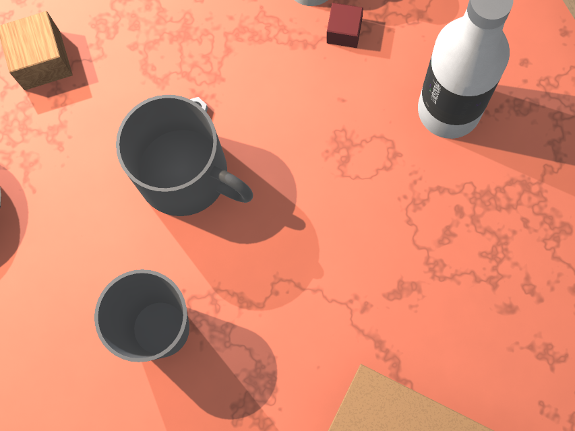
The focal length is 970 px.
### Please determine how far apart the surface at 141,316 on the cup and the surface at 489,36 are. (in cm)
~39.2 centimeters

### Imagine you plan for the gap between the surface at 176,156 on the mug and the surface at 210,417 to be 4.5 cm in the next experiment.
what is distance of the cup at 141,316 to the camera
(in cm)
~87 centimeters

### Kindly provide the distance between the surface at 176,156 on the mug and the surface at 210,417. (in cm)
~24.1 centimeters

